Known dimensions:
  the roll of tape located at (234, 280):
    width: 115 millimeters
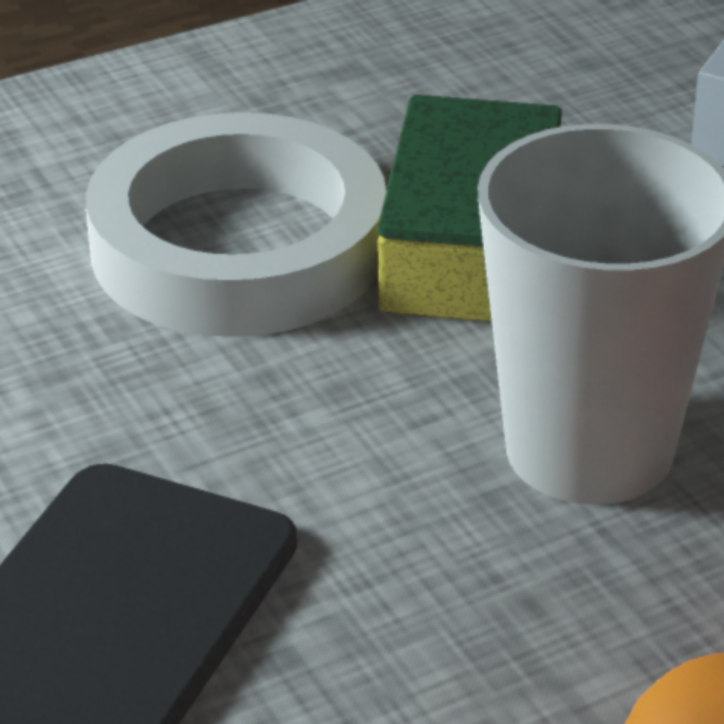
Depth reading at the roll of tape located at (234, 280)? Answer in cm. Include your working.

Physical size ≈ 11.5 cm (given)
Edges: (88, 225), (377, 225)
Size in pixels = 377 - 88 = 289 px
Focal length ≈ 2280 px
Distance from the camera = focal length × physical size / size in pixels = 2280 × 11.5 / 289 = 90.7 cm
